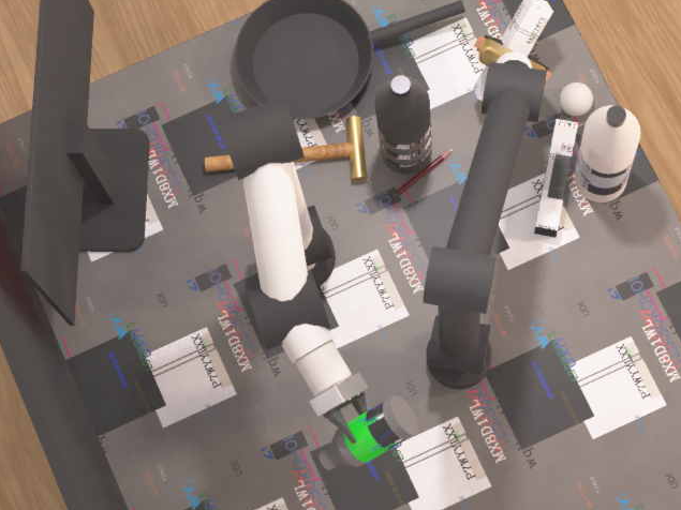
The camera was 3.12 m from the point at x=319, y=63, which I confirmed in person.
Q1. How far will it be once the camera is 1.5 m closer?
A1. 1.62 m

